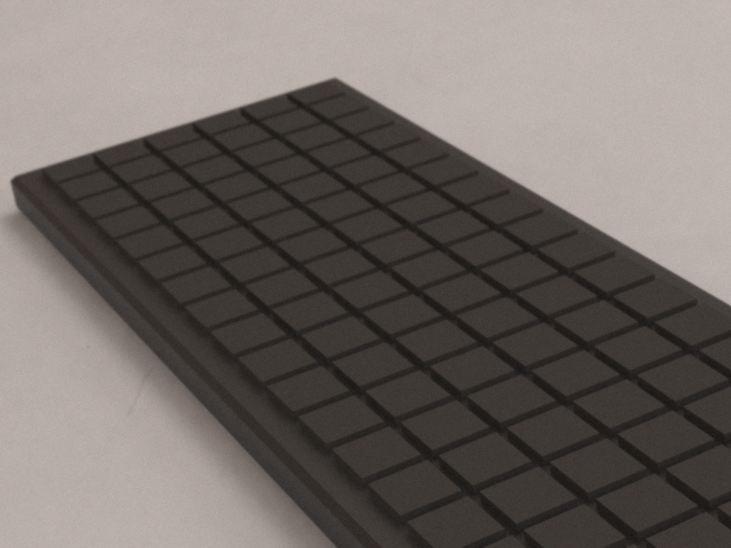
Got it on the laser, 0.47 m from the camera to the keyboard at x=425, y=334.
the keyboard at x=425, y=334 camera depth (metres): 0.47
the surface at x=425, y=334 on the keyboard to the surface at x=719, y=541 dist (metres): 0.12
